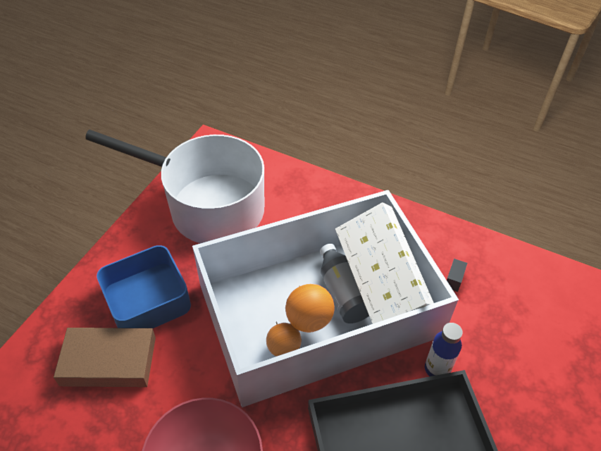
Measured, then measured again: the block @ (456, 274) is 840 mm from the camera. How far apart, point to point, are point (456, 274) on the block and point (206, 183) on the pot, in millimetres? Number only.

401

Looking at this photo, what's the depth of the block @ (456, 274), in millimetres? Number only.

840

